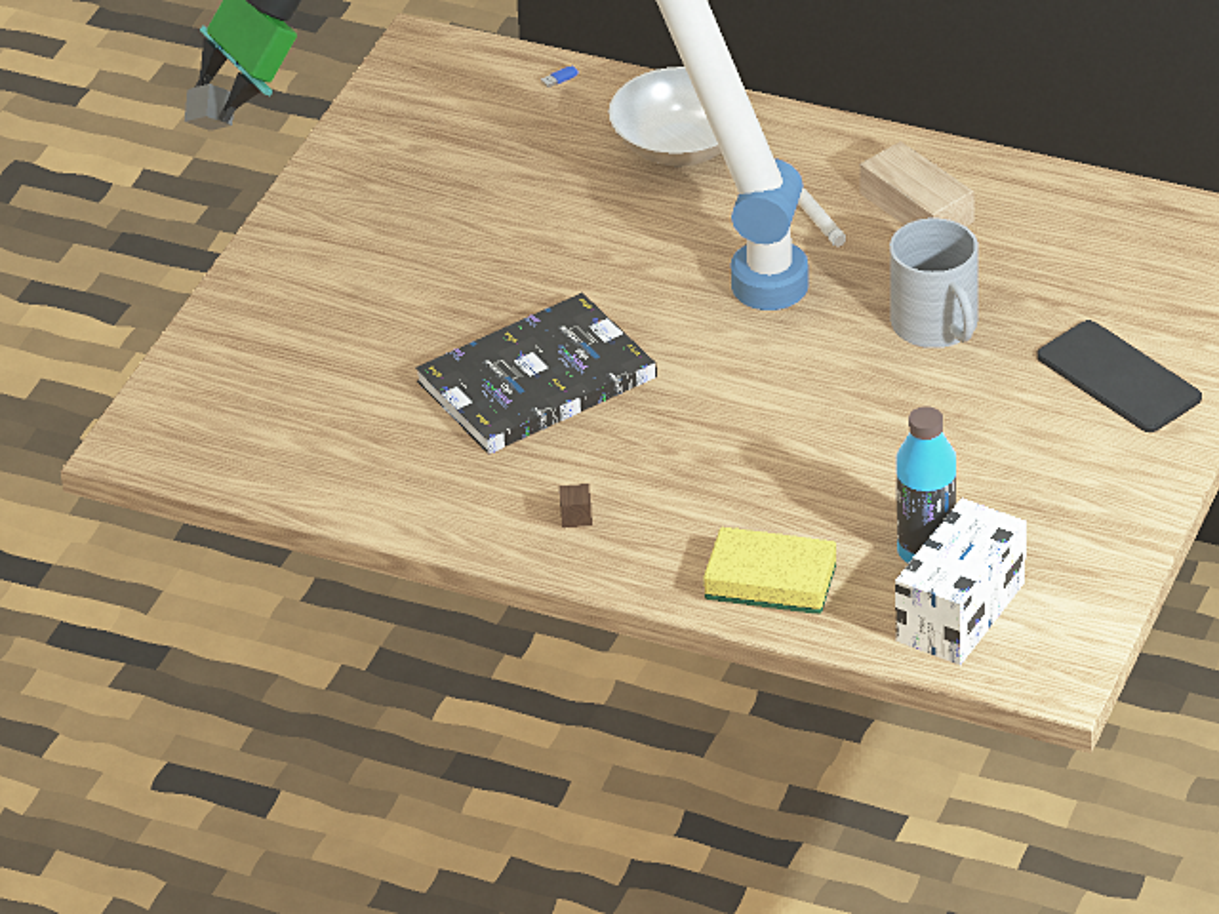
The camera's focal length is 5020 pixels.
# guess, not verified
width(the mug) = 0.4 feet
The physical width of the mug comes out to 0.3 feet.
